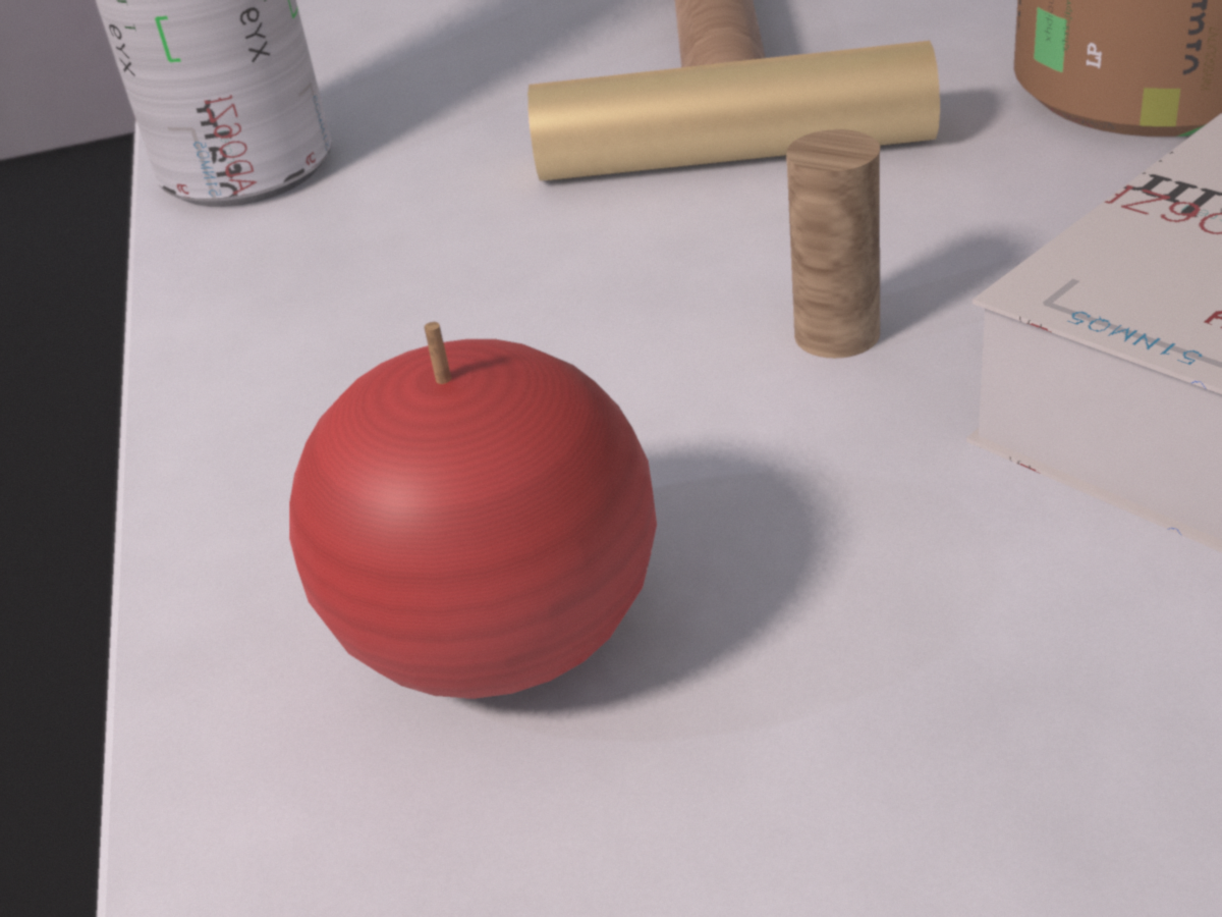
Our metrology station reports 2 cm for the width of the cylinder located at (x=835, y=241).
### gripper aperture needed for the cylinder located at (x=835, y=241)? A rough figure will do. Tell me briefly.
2 cm wide.

